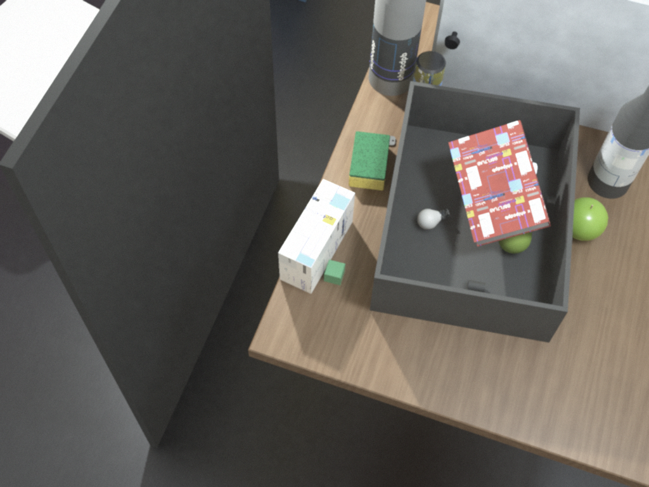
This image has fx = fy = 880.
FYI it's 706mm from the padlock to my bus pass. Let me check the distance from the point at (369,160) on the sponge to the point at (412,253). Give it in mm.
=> 188
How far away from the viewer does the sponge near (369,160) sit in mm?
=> 1577
